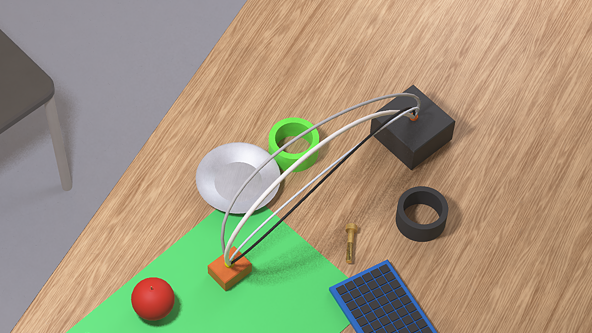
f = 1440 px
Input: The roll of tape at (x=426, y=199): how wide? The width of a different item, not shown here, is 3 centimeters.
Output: Edge to edge, the roll of tape at (x=426, y=199) spans 10 centimeters.
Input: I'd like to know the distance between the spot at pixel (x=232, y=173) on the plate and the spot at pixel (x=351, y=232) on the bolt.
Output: The spot at pixel (x=232, y=173) on the plate and the spot at pixel (x=351, y=232) on the bolt are 27 centimeters apart.
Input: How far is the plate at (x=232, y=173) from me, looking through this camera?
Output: The distance from the camera to the plate at (x=232, y=173) is 289 centimeters.
